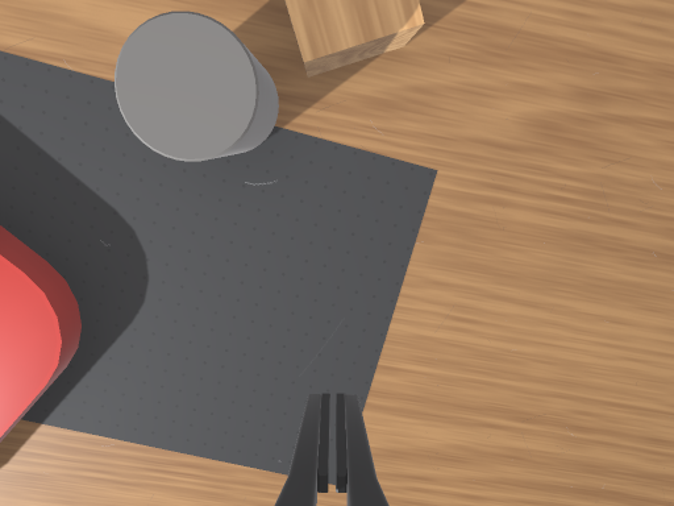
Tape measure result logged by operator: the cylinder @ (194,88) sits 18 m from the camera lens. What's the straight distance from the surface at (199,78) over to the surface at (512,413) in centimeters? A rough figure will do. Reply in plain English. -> About 28 centimetres apart.
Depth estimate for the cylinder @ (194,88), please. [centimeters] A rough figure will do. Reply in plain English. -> That 18 m doesn't fit this picture. I'd estimate 18 centimetres.
